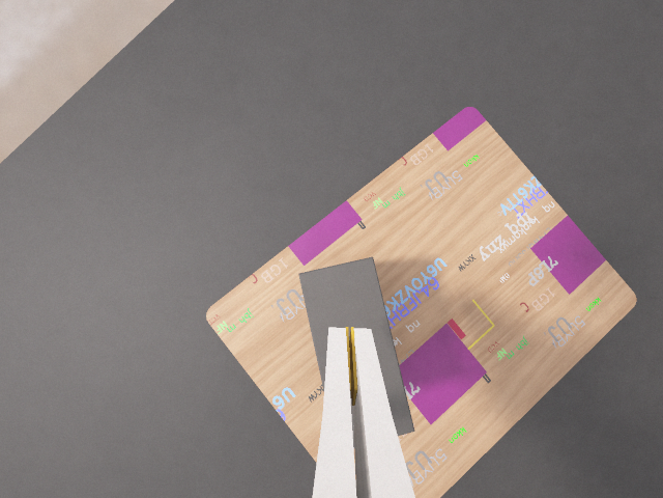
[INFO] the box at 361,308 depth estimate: 156 mm.
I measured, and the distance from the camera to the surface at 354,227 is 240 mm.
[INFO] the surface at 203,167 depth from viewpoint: 238 mm.
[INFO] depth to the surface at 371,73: 257 mm.
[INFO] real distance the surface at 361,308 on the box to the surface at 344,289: 14 mm.
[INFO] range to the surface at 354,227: 240 mm.
